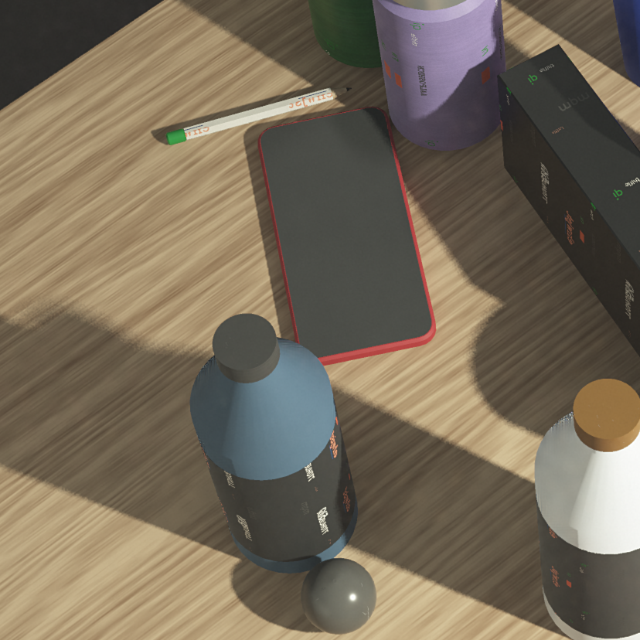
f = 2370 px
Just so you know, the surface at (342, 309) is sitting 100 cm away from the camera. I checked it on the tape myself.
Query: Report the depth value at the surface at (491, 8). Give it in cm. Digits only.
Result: 96.8
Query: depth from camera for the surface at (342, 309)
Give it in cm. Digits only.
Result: 100
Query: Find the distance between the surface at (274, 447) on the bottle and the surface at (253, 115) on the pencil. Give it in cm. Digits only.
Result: 24
